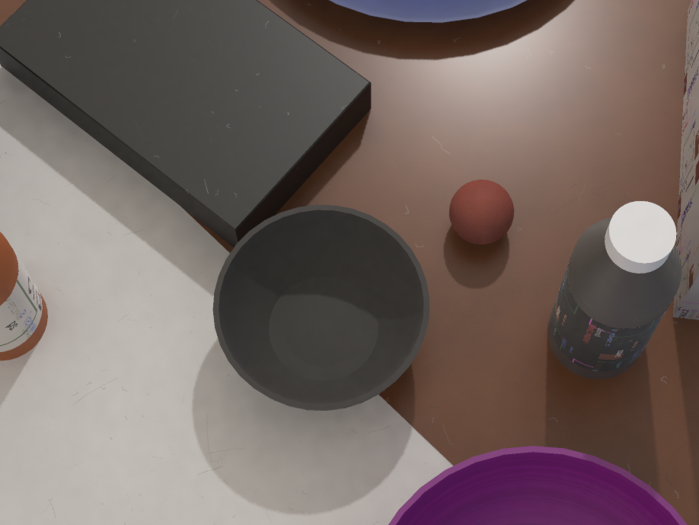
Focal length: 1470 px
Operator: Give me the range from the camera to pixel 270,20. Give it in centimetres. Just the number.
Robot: 82.4
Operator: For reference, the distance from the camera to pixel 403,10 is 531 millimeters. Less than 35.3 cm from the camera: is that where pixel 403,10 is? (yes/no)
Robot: no
